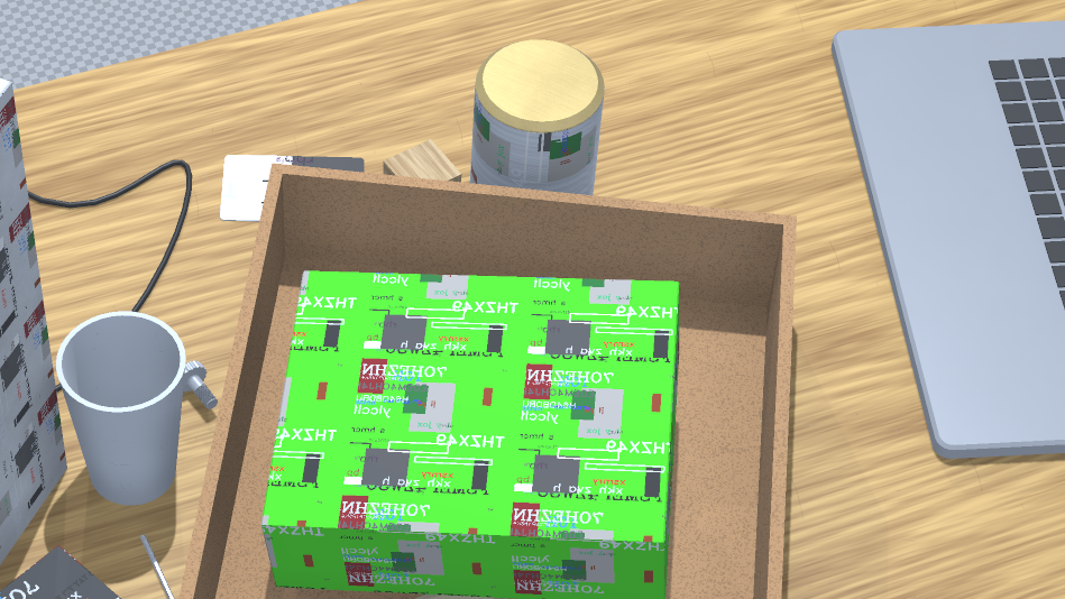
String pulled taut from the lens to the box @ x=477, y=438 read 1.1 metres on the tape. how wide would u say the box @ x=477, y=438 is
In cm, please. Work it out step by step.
Depth ≈ 110.0 cm (given)
Opposite edges: (277, 424), (673, 443)
Size in the image = √((673 - 277)² + (443 - 424)²) = 396 px
Focal length ≈ 2580 px
True size = depth · size in the image / focal length = 110.0 · 396 / 2580 = 16.9 cm
